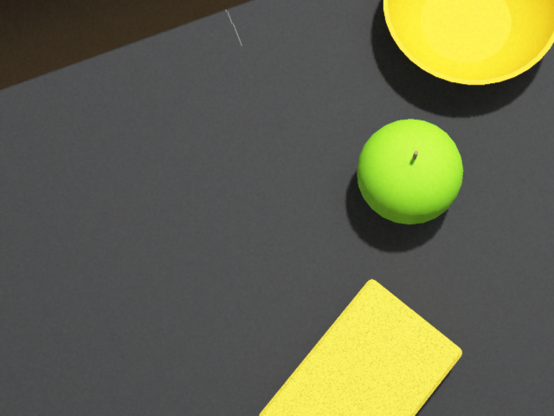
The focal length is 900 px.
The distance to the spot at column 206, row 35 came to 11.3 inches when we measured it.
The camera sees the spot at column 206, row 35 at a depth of 11.3 inches.
